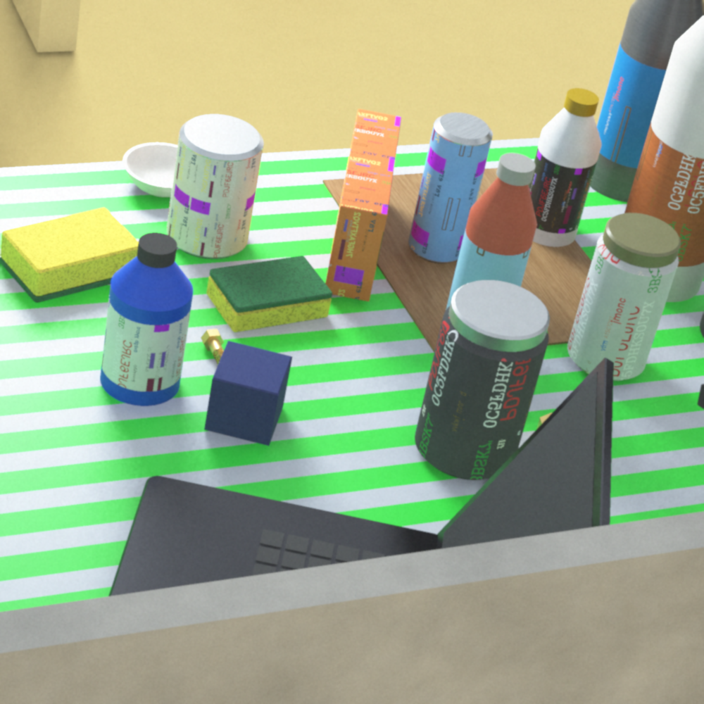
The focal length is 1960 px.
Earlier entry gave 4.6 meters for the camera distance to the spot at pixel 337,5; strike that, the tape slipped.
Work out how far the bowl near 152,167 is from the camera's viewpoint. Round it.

1.8 meters

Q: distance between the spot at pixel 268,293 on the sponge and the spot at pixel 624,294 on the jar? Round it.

0.3 meters

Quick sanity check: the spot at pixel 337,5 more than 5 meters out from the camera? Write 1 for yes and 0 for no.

0

